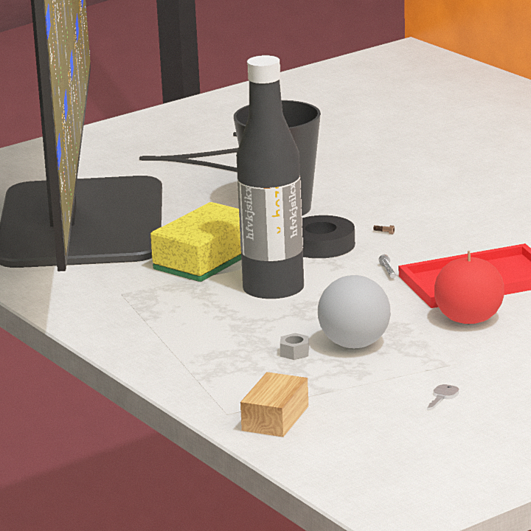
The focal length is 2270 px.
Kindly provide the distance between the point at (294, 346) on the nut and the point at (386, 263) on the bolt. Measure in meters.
0.21 m
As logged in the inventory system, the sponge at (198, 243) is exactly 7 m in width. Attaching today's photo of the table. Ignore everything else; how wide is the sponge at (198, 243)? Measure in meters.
That 7 m doesn't fit this picture. I'd estimate 0.1 m.
